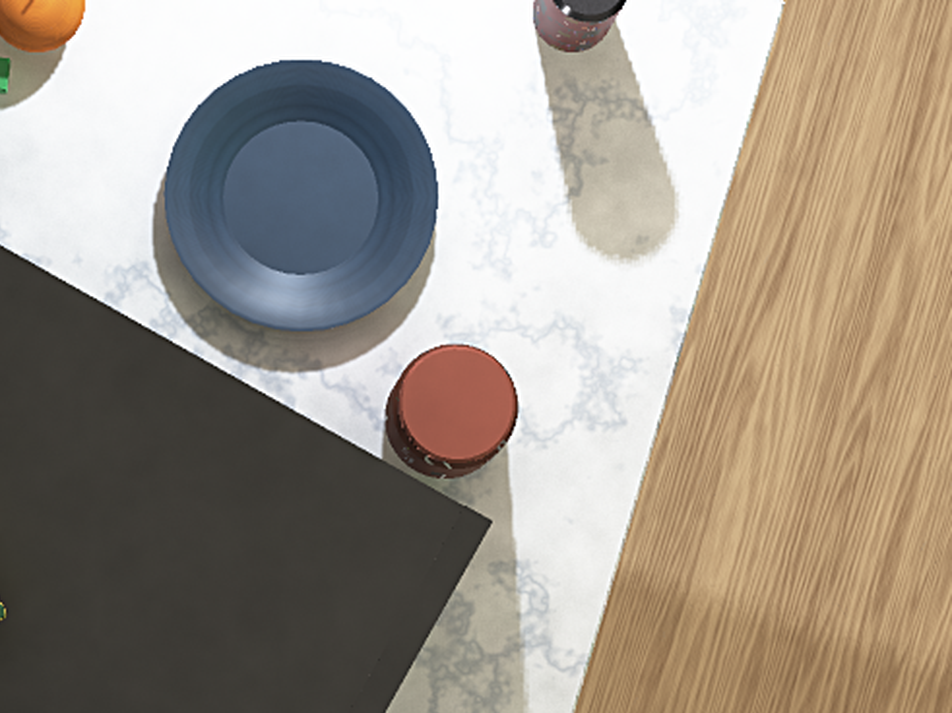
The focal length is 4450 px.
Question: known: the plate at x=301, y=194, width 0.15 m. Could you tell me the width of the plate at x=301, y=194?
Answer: 0.15 m

